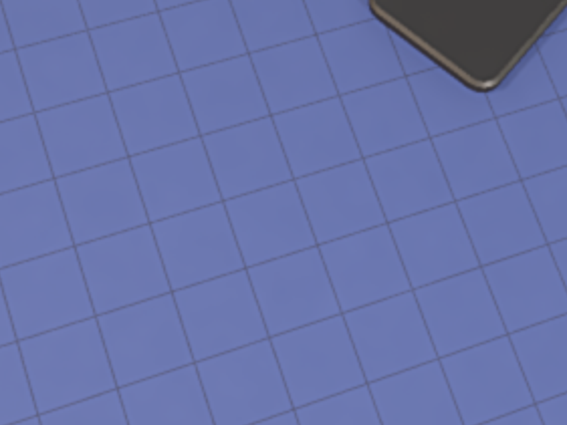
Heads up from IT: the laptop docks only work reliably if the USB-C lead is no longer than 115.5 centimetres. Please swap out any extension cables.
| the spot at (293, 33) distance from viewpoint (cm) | 38.2 |
